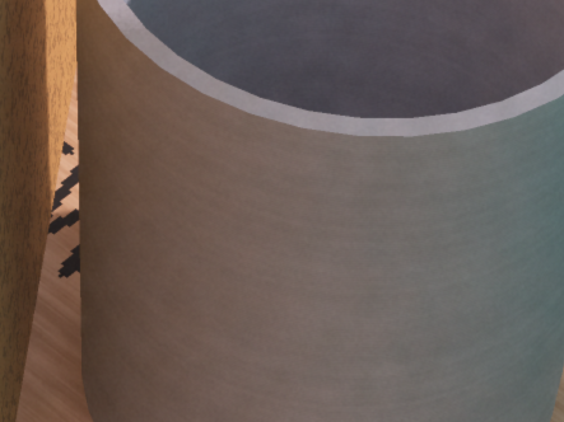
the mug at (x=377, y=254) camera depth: 310 mm.
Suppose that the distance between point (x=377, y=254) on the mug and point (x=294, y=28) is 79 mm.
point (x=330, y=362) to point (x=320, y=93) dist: 76 mm.
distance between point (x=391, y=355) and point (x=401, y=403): 12 mm.
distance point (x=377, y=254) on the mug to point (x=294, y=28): 79 mm.
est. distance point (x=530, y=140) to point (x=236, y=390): 61 mm.
